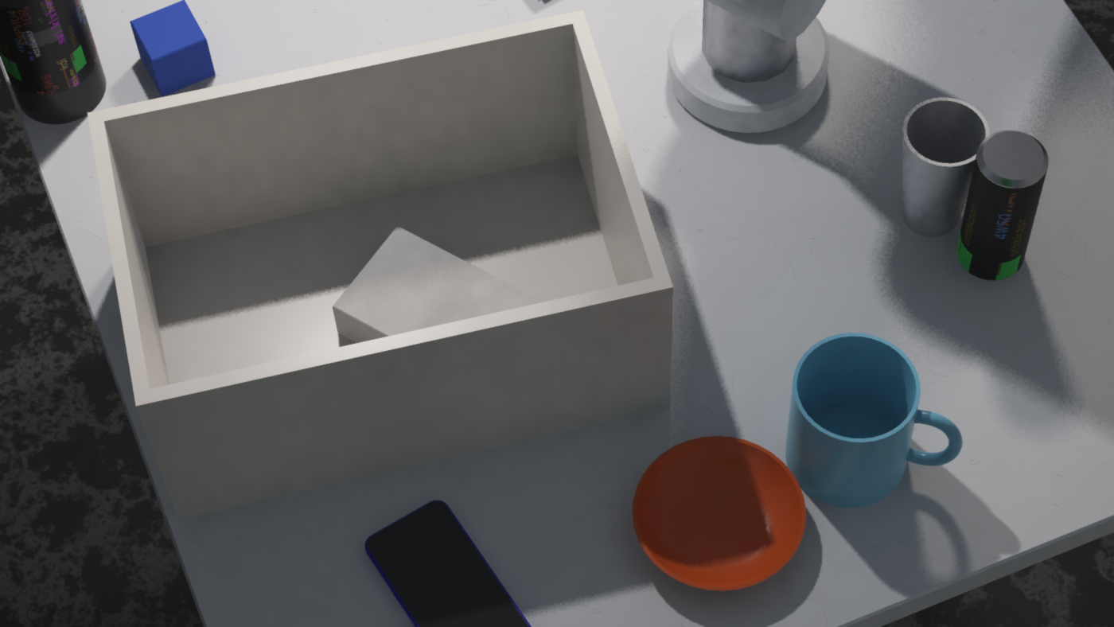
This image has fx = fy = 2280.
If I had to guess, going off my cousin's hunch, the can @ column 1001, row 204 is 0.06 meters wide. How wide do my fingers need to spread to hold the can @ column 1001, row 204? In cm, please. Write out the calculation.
Distance from the camera ≈ 171.6 cm
Opposite edges: (968, 197), (1035, 213)
Span in the image = √((1035 − 968)² + (213 − 197)²) = 69 px
True span = distance from the camera × span in the image / focal length = 171.6 × 69 / 2280 = 5.2 cm
